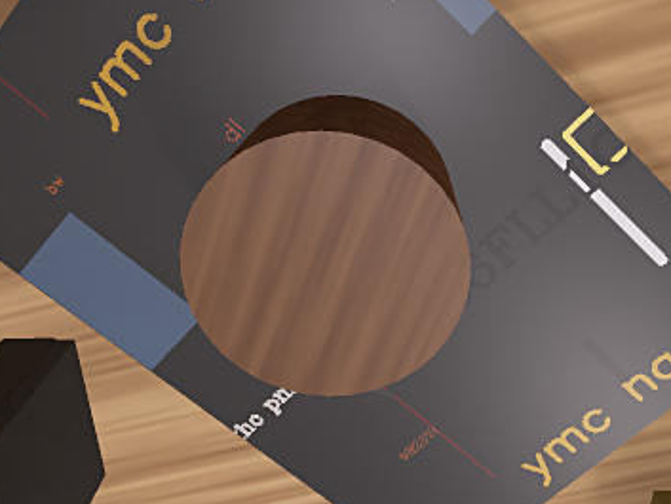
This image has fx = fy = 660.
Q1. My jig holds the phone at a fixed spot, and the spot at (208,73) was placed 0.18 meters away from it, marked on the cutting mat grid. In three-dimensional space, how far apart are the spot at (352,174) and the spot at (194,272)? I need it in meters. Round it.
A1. 0.04

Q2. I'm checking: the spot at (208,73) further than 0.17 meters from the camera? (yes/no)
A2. yes

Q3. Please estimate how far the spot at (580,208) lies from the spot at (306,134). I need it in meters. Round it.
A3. 0.09

